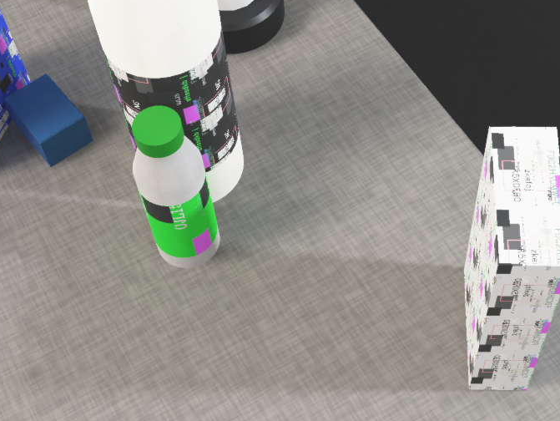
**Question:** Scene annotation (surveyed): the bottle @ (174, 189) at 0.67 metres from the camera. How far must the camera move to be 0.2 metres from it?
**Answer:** 0.47 metres

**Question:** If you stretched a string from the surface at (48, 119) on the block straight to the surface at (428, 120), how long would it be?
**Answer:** 0.29 metres

